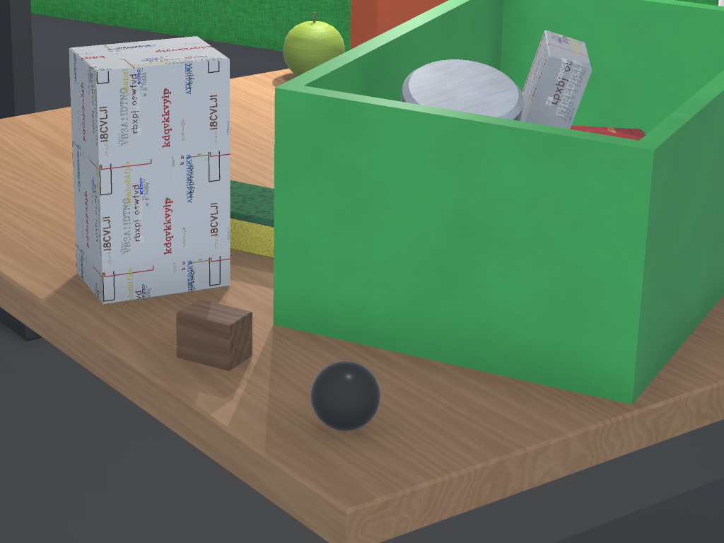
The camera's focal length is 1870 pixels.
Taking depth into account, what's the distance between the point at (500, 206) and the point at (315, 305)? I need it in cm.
16.1 centimetres
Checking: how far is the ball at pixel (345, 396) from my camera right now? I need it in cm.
112 centimetres
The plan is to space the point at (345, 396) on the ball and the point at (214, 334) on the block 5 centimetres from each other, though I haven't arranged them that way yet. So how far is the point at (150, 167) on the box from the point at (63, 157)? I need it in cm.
34.2 centimetres
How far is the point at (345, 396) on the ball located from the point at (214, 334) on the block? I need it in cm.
13.4 centimetres
